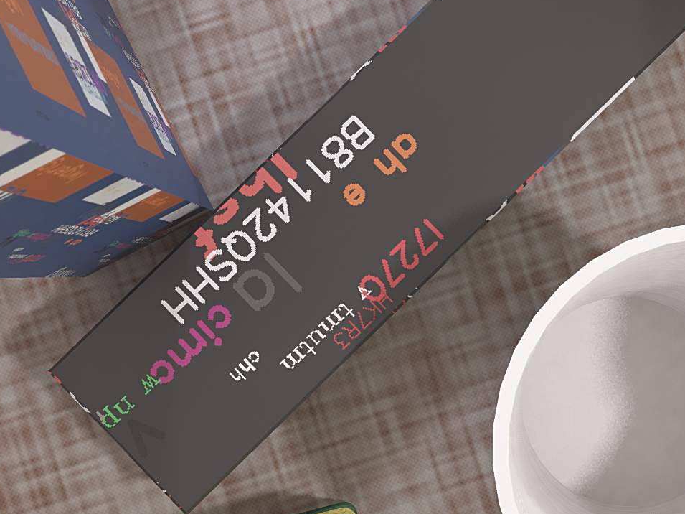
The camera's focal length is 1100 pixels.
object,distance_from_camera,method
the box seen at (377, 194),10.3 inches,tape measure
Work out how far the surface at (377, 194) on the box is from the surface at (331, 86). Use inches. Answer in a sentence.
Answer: The segment joining the surface at (377, 194) on the box and the surface at (331, 86) has a length of 1.9 inches.
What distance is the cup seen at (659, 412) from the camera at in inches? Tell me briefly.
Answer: The cup seen at (659, 412) sits 11.4 inches from the camera.
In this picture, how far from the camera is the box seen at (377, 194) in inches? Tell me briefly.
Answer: The depth of the box seen at (377, 194) is 10.3 inches.
